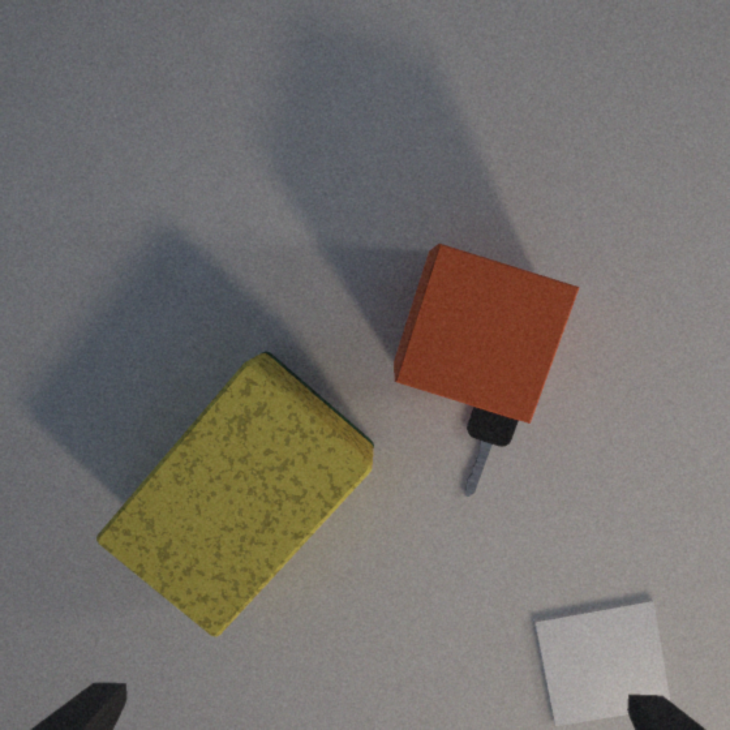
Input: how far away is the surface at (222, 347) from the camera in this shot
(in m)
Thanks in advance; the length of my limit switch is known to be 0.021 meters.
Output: 0.284 meters.
